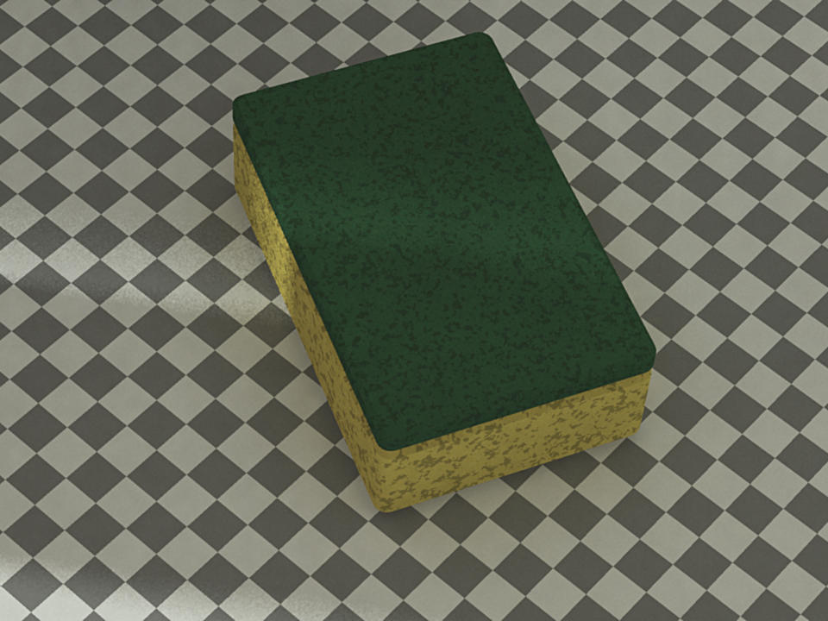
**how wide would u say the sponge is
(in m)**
around 0.061 metres

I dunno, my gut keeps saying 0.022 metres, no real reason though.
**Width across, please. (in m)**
around 0.061 metres

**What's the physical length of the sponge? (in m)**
around 0.09 metres

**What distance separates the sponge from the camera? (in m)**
around 0.471 metres

